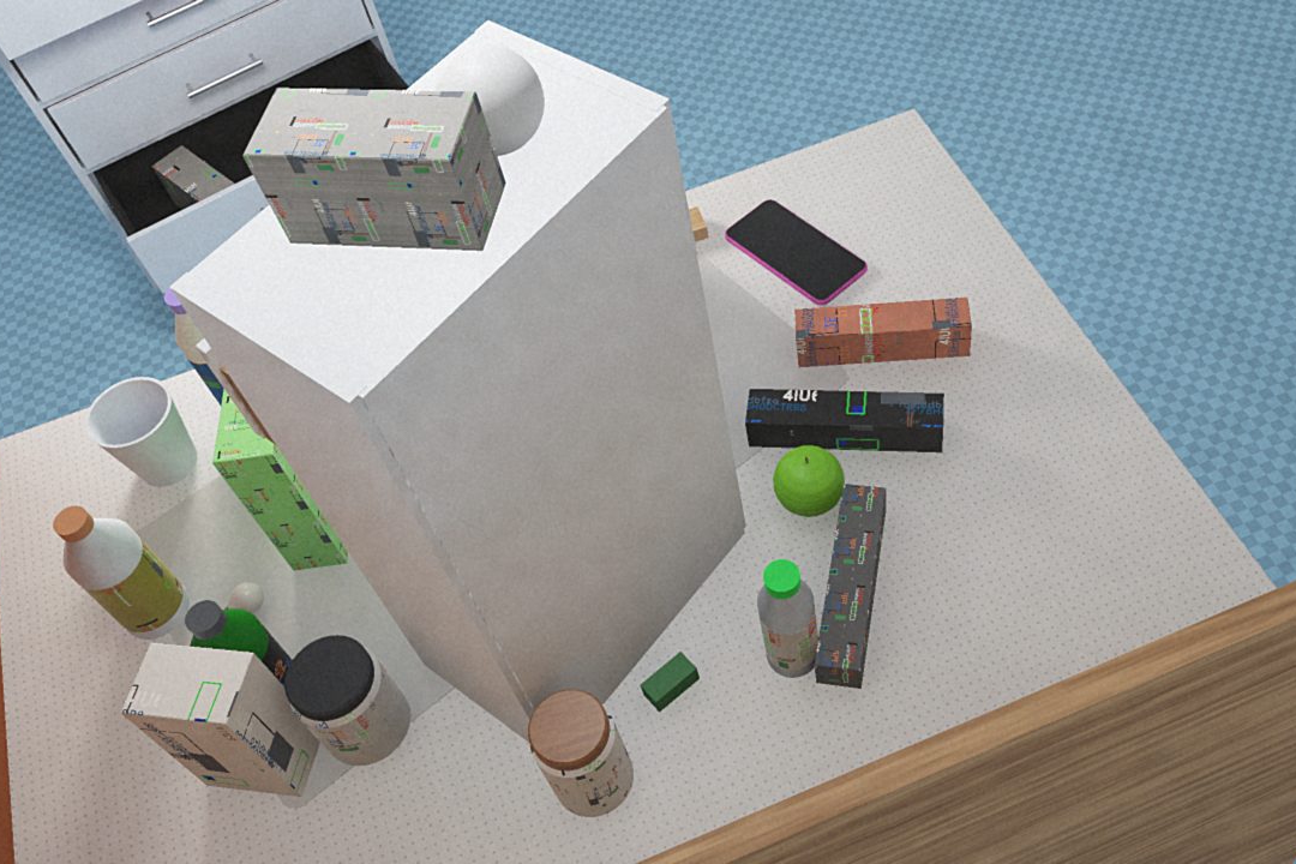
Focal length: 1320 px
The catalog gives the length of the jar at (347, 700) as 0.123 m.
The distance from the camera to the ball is 0.774 m.
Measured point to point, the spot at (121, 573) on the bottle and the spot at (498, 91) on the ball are 0.659 m apart.
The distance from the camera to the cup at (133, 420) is 1.368 m.
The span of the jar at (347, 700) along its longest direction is 0.123 m.
